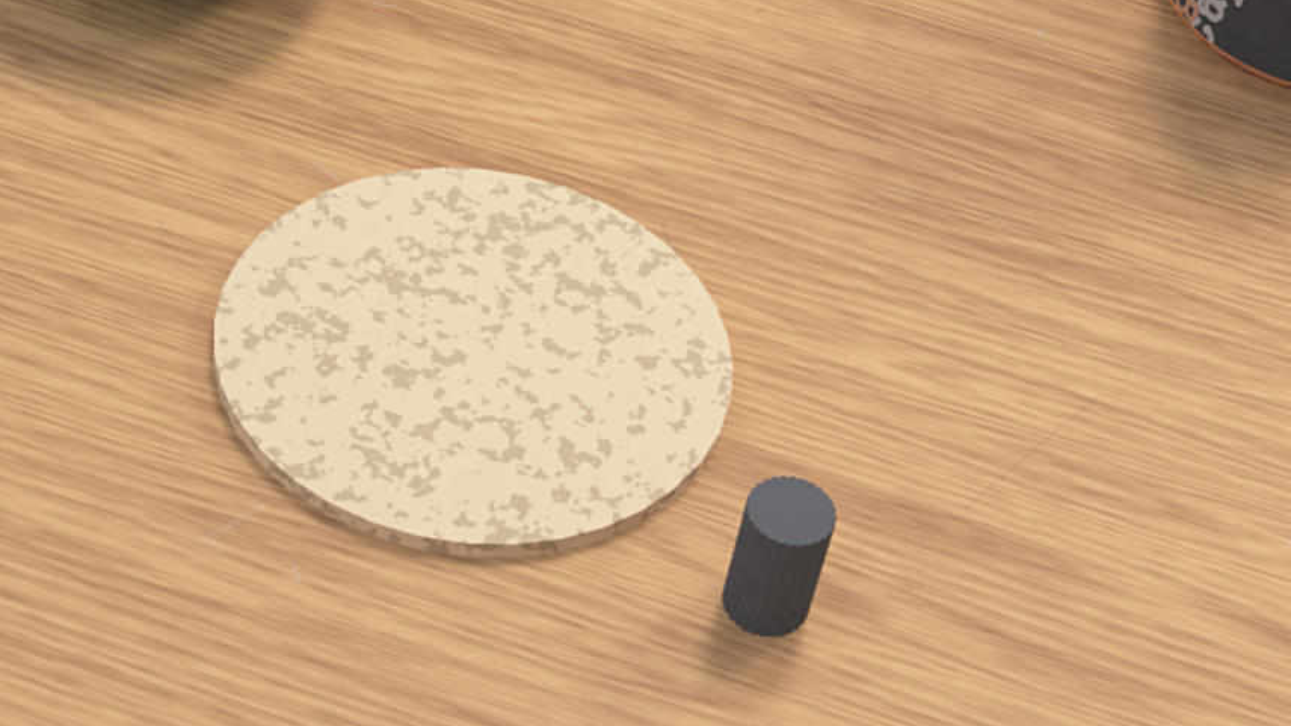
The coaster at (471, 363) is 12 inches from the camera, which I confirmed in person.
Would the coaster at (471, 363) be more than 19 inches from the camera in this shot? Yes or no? no
